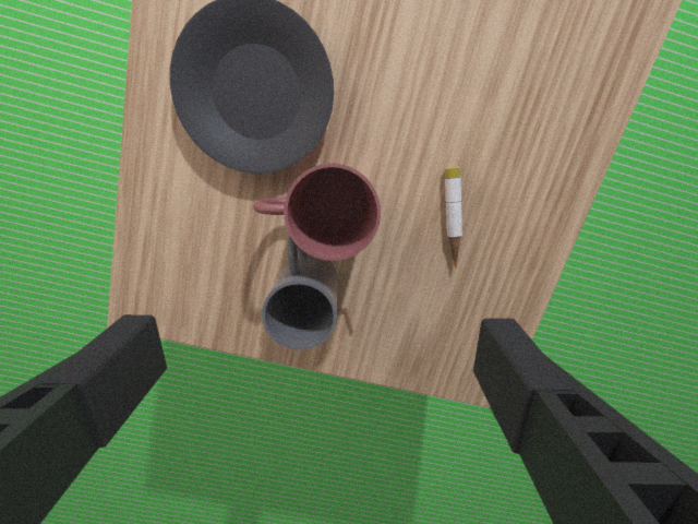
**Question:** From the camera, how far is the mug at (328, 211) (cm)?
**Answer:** roughly 39.2 cm

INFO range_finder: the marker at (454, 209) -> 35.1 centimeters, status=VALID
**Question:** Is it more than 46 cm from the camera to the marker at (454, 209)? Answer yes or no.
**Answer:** no

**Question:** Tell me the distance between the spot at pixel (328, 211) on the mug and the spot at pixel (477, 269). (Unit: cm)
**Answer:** roughly 18.2 cm

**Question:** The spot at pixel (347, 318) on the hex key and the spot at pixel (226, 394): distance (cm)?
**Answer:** roughly 85.7 cm

